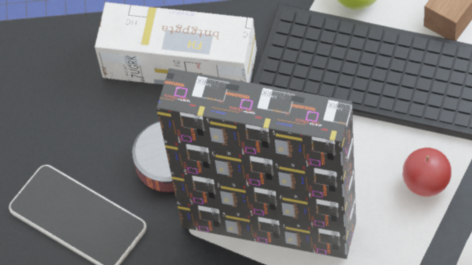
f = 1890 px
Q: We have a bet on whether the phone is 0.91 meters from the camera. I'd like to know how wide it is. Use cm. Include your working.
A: Depth ≈ 225.9 cm
Edge pixels: (62, 243), (93, 191)
Span in pixels = √((93 − 62)² + (243 − 191)²) = 61 px
Physical span = depth × span in pixels ÷ focal length = 225.9 × 61 ÷ 1890 = 7.3 cm
